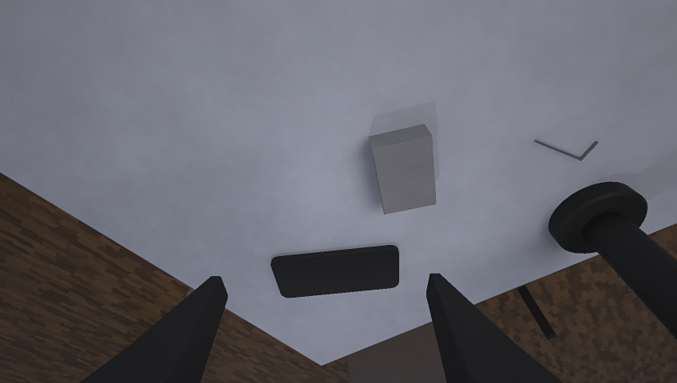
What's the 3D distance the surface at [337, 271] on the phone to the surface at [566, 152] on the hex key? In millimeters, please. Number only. 273
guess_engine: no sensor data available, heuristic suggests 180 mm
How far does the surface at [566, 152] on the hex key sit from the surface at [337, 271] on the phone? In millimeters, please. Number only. 273
